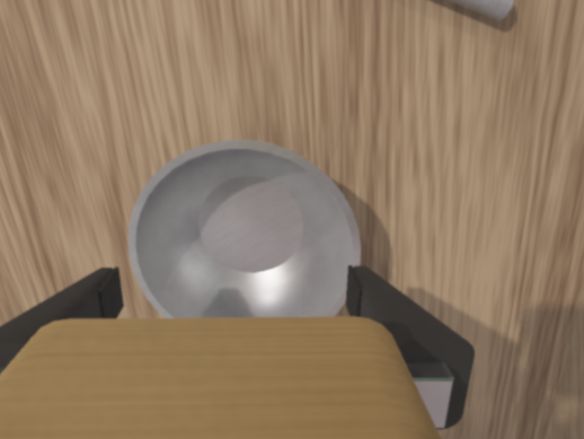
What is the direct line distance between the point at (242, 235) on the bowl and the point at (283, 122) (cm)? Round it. 5 centimeters
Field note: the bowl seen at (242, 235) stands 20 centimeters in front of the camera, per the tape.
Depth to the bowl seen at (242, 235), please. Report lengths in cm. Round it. 20 centimeters
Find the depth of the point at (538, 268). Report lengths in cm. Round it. 21 centimeters
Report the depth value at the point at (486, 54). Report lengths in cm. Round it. 17 centimeters
